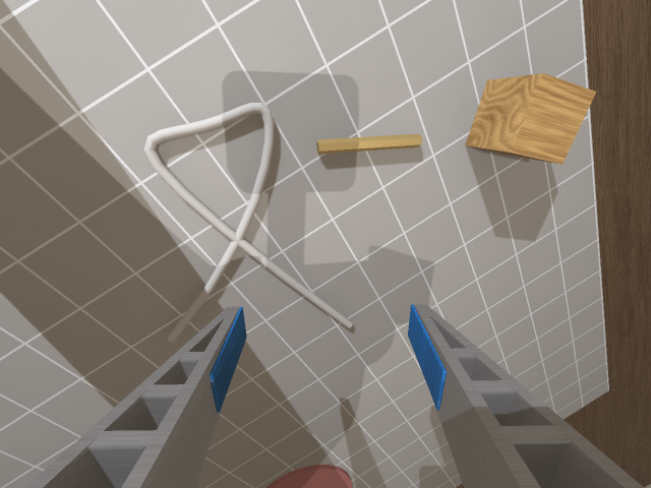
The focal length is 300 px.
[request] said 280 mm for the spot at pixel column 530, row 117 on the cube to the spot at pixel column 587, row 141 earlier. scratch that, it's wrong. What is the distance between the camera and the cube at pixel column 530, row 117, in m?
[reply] approximately 0.162 meters
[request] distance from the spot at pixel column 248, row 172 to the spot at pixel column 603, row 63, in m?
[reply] approximately 1.37 meters
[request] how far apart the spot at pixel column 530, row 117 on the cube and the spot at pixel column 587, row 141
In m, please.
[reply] approximately 0.11 meters
